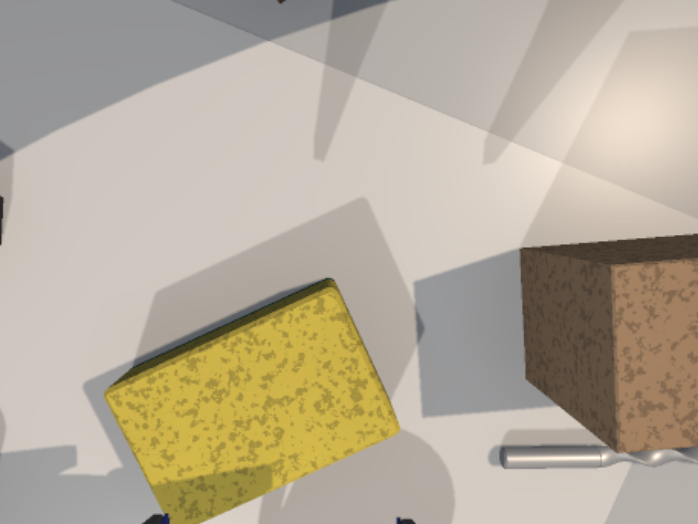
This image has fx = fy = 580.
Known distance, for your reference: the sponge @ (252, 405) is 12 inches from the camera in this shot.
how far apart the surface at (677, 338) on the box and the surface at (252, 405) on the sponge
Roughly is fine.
8 inches
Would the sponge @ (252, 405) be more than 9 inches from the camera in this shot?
yes
